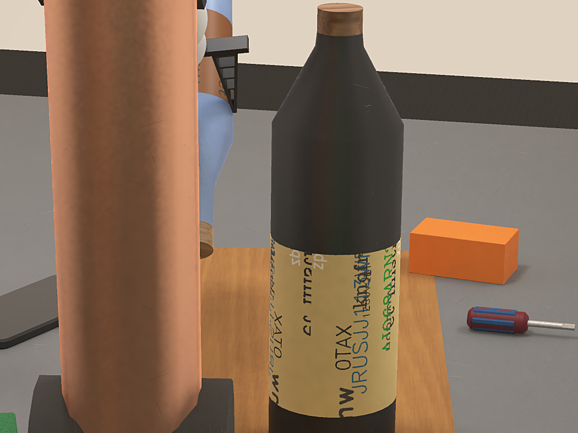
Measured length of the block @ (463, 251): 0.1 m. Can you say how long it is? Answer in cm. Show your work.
Physical span = 10.0 cm (your figure)
So the length is 10.0 cm.
